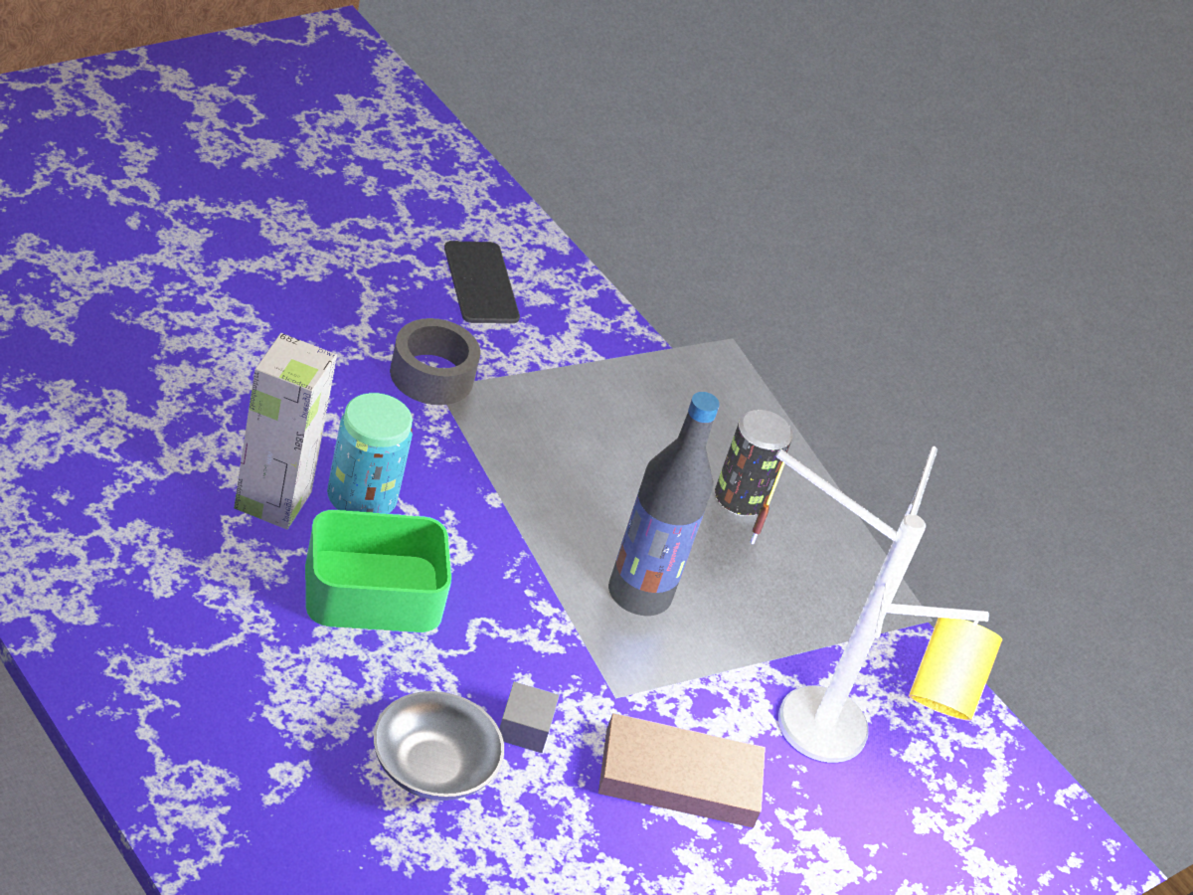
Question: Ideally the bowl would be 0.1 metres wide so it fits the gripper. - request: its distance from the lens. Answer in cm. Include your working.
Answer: Actual span ≈ 13.3 cm
Edges: (375, 745), (503, 745)
Span in the image = 503 − 375 = 128 px
Focal length ≈ 2230 px
Depth = focal length × actual span / span in the image = 2230 × 13.3 / 128 = 231.7 cm
